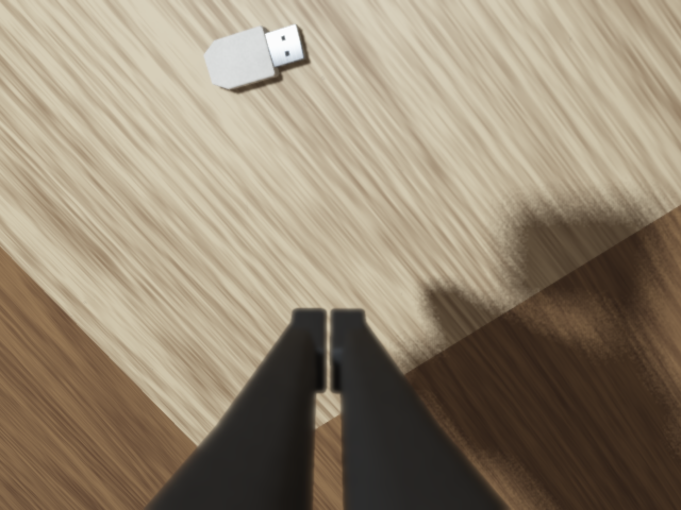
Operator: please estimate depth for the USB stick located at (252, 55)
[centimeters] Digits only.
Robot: 18
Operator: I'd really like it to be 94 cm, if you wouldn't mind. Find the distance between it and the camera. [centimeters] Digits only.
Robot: 18
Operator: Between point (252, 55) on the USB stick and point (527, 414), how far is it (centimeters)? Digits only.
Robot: 19
